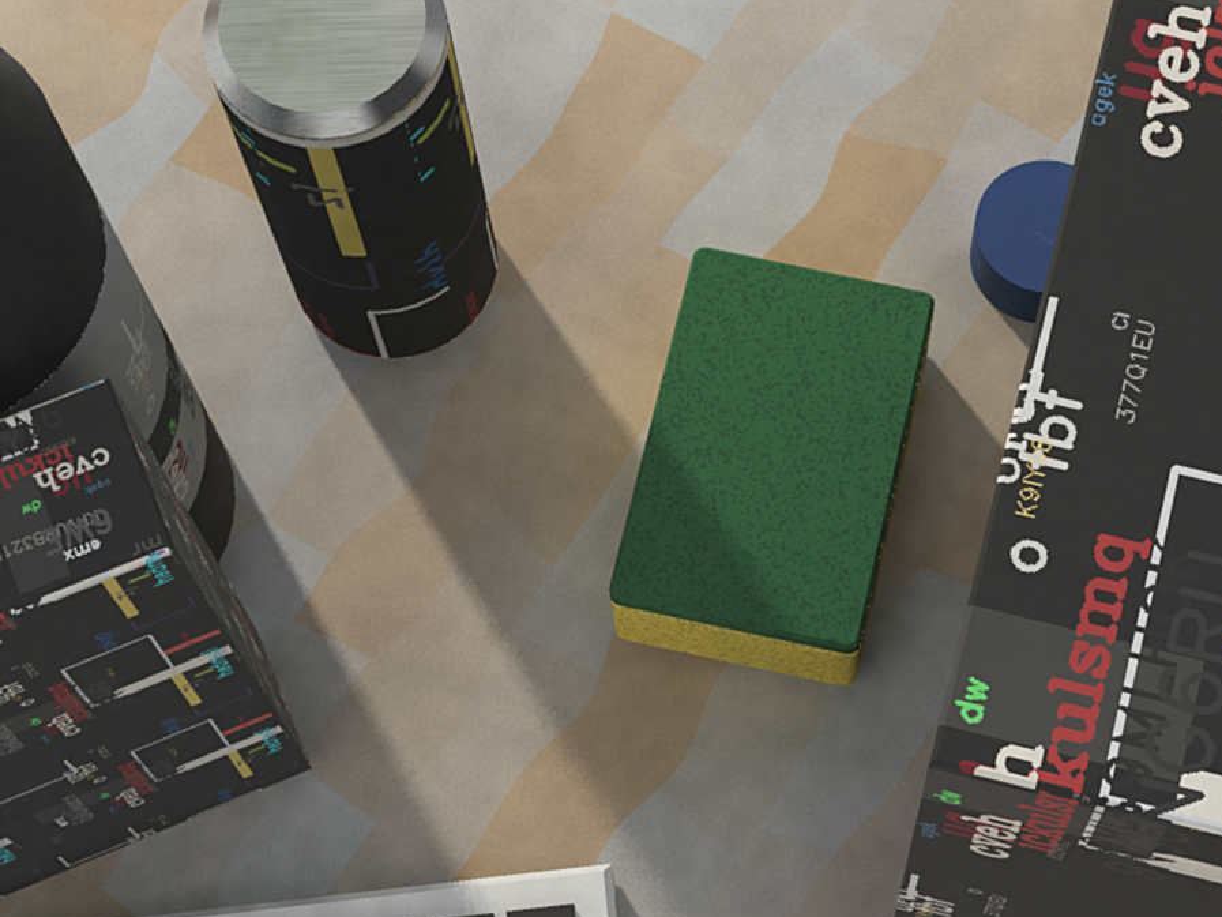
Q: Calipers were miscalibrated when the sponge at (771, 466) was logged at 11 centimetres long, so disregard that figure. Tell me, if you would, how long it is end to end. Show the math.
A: Distance from the camera ≈ 69.9 cm
Edges: (726, 662), (812, 269)
Size in pixels = √((812 - 726)² + (662 - 269)²) = 402 px
Focal length ≈ 2830 px
Physical size = distance from the camera × size in pixels / focal length = 69.9 × 402 / 2830 = 9.9 cm
